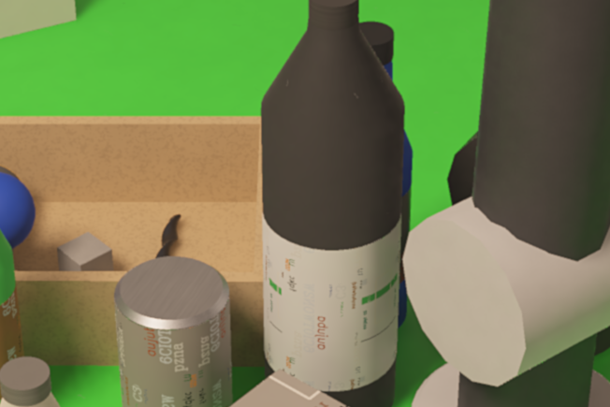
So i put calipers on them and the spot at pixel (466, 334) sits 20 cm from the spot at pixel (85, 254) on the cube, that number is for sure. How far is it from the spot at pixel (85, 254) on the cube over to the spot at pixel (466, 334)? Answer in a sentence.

A straight line from the spot at pixel (85, 254) on the cube to the spot at pixel (466, 334) would be 20 cm long.

